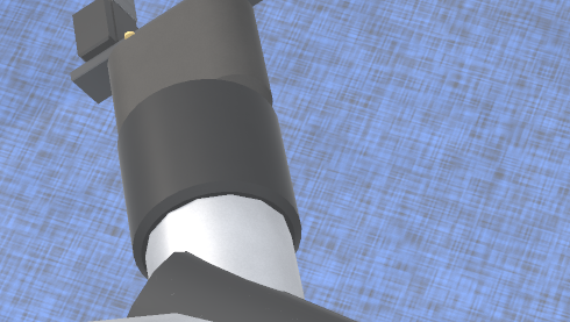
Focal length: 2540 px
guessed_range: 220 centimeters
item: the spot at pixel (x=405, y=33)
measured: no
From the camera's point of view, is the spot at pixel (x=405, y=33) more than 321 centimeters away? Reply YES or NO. NO.
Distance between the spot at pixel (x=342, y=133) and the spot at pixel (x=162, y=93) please 151 centimeters.
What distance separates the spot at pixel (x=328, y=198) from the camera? 246 centimeters.
